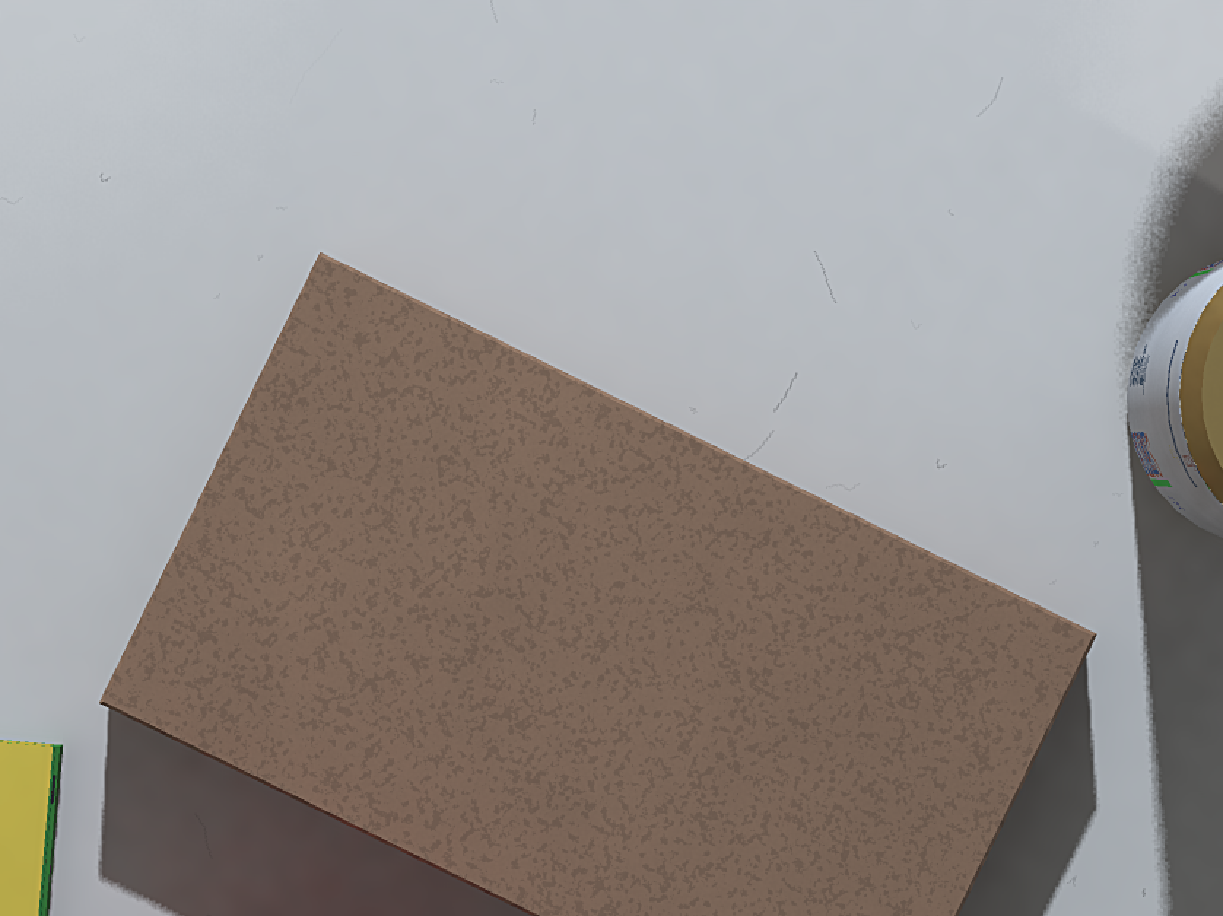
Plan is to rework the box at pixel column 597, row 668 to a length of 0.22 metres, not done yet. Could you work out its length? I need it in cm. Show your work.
Distance ≈ 132.9 cm
Opposite edges: (209, 477), (985, 859)
Apparent span = √((985 - 209)² + (859 - 477)²) = 865 px
Focal length ≈ 6130 px
True span = distance × apparent span / focal length = 132.9 × 865 / 6130 = 18.8 cm
